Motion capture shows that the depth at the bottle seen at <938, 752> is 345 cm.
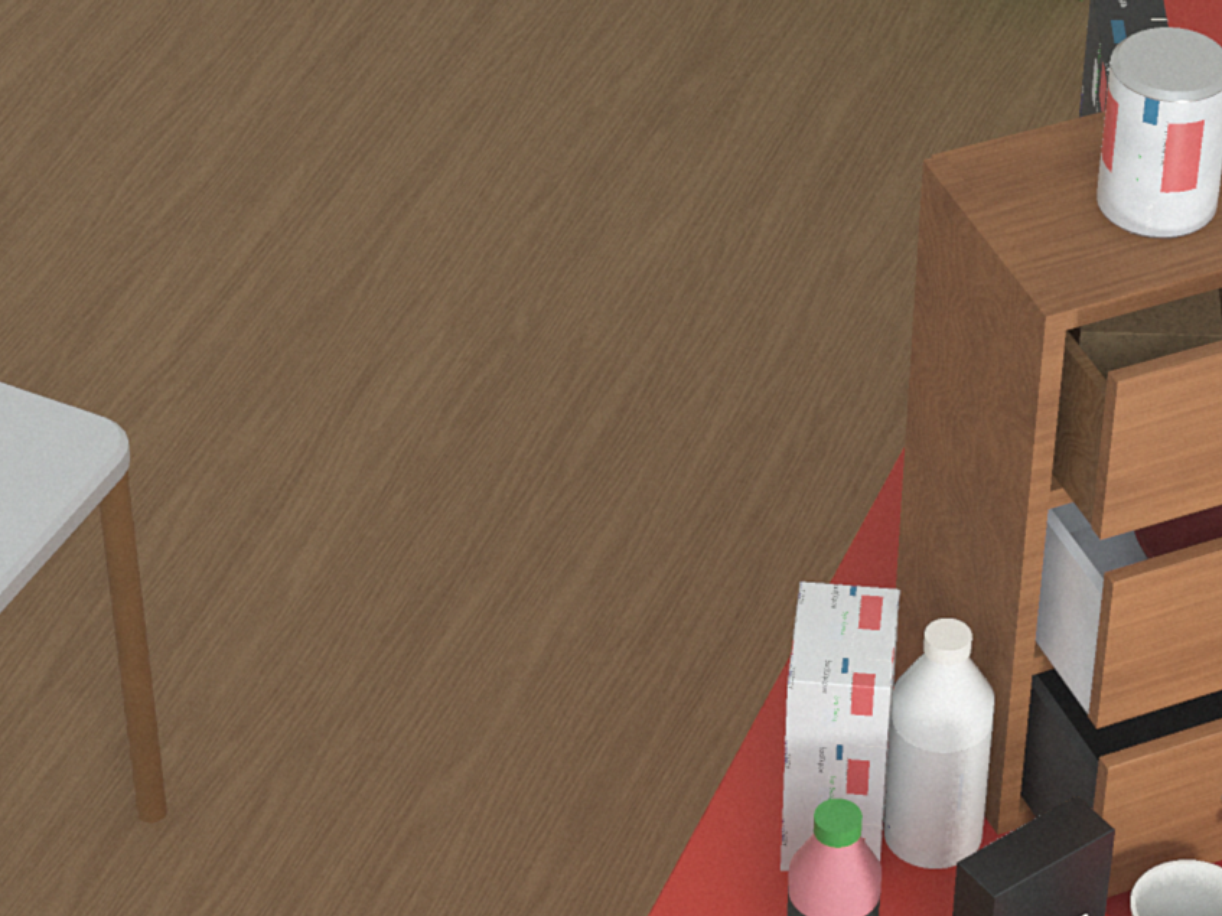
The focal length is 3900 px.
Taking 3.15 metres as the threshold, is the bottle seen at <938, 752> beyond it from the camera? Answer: Yes.
